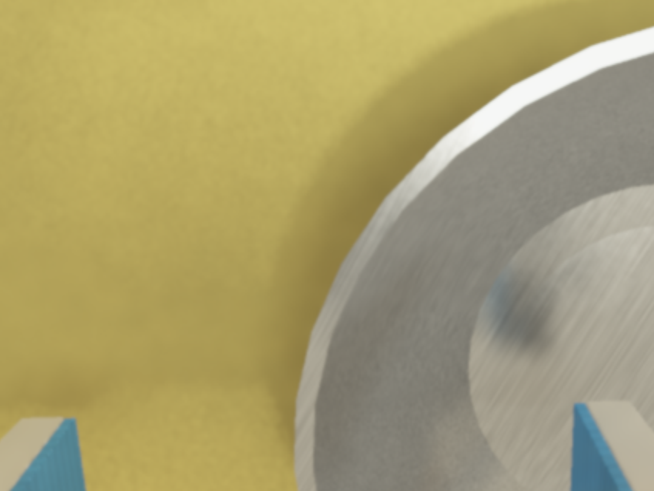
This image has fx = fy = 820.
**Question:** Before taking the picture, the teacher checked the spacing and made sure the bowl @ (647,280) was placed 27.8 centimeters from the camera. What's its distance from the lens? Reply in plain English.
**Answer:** The camera sees the bowl @ (647,280) at a depth of 27.8 centimeters.

